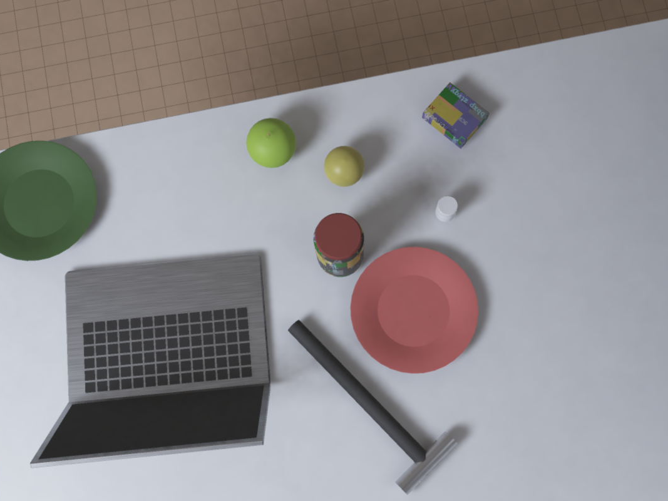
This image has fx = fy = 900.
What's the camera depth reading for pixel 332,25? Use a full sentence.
Relative to the camera, pixel 332,25 sits at a depth of 230cm.
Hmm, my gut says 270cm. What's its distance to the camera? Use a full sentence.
Pixel 332,25 has a depth from the camera of 230cm.
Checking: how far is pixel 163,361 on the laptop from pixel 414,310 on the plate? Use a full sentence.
Measured in 3D, the distance from pixel 163,361 on the laptop to pixel 414,310 on the plate is 41cm.
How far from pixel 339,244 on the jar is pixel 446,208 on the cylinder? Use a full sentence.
The 3D distance between pixel 446,208 on the cylinder and pixel 339,244 on the jar comes to 21cm.
